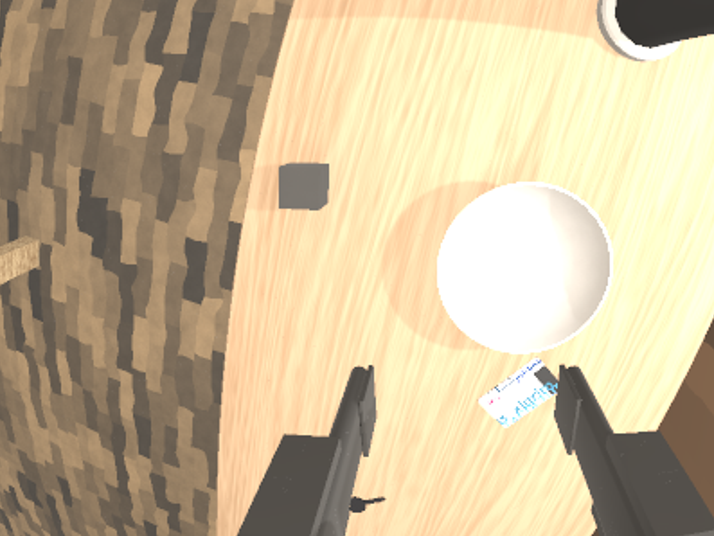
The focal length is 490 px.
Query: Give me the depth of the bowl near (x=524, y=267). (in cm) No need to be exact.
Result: Approximately 47 cm
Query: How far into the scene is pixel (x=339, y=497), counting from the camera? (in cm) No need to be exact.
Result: Approximately 12 cm
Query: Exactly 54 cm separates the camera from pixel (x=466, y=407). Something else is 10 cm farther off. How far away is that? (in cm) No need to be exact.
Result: 64 cm
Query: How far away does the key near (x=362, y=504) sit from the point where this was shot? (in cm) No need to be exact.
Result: Approximately 61 cm
